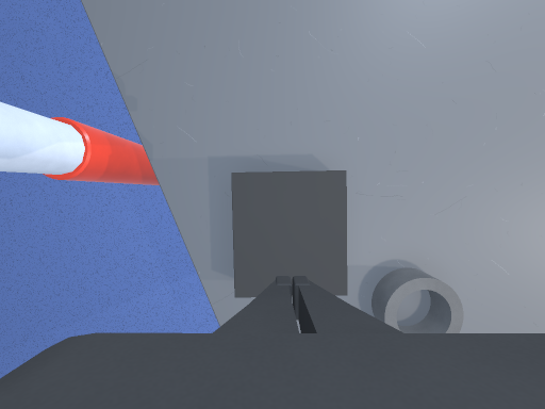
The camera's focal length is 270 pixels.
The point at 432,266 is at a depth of 41 cm.
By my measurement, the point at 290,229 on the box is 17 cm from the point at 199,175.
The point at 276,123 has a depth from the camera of 41 cm.
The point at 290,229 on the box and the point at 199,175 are 17 cm apart.
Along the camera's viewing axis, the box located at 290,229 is 35 cm out.
